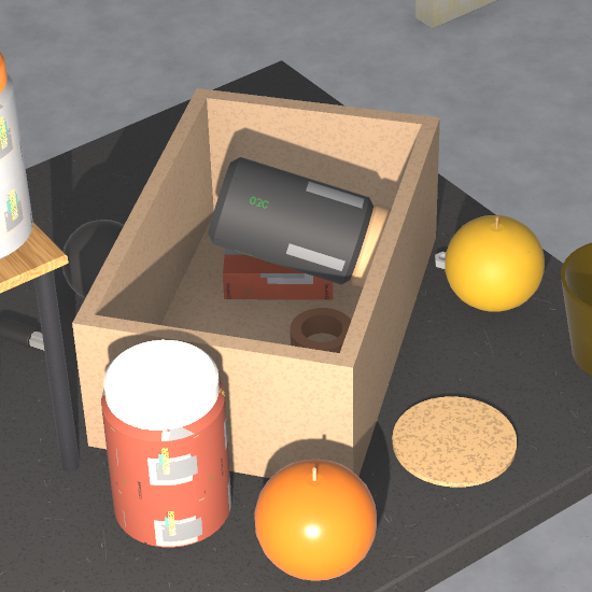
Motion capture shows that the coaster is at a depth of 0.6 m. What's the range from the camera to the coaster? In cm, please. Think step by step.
Depth ~ 60.0 cm (given)
No estimate is needed, so the answer is 60.0 cm.
